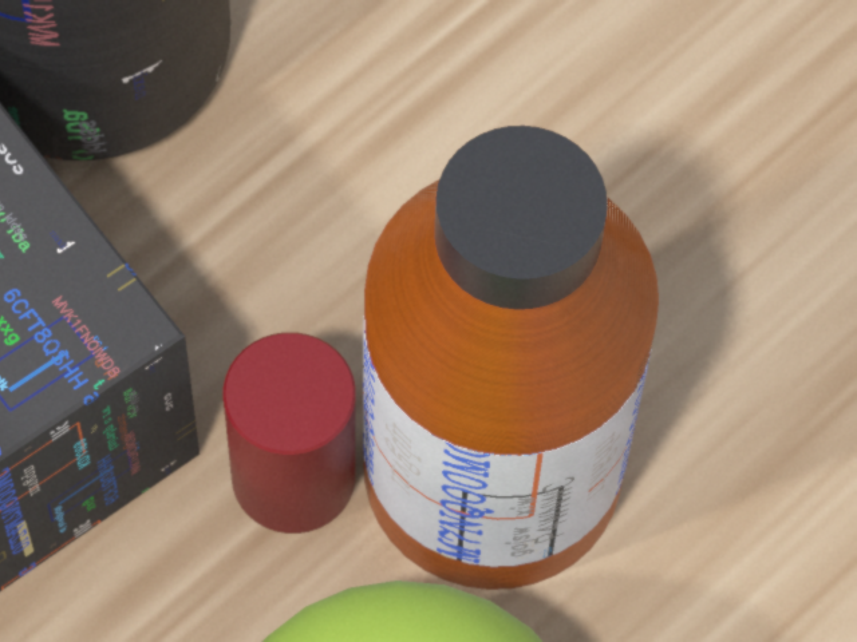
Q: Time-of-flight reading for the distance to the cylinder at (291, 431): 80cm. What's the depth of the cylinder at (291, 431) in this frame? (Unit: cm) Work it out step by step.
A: Distance from the camera = 80.0 cm (as stated)
There's nothing to calculate: the depth is 80.0 cm.
